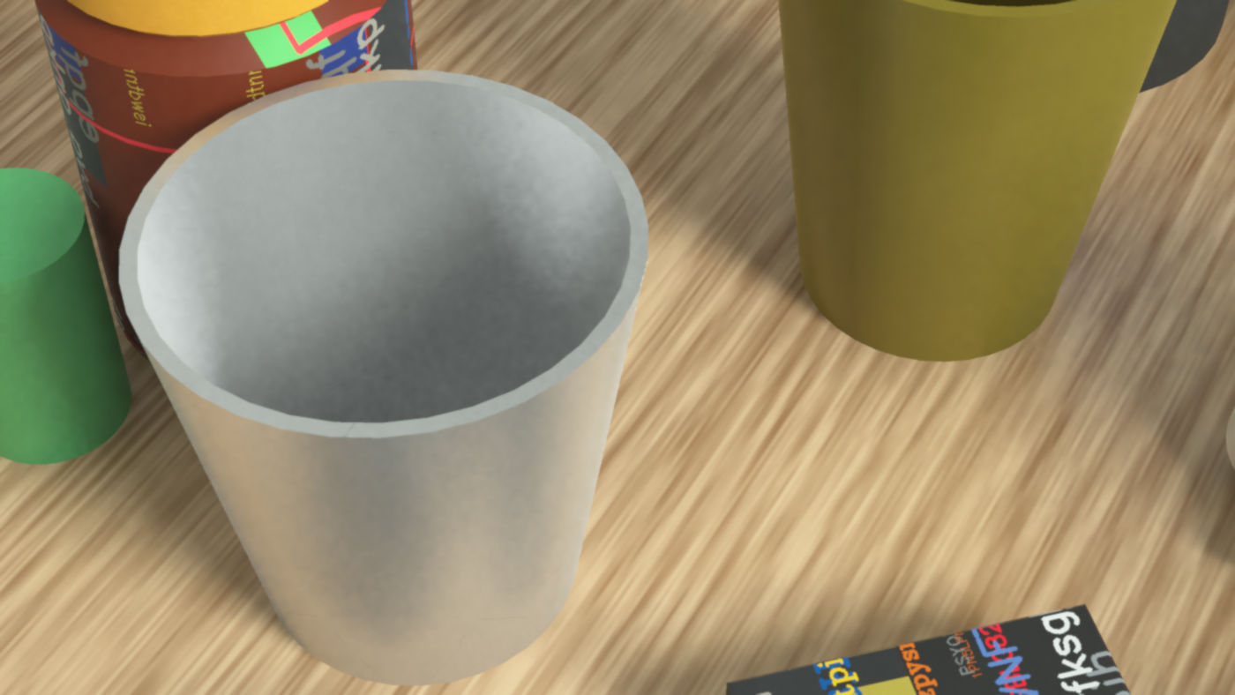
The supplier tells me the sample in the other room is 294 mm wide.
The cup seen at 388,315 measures 83 mm across.
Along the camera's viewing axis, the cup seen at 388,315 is 404 mm out.
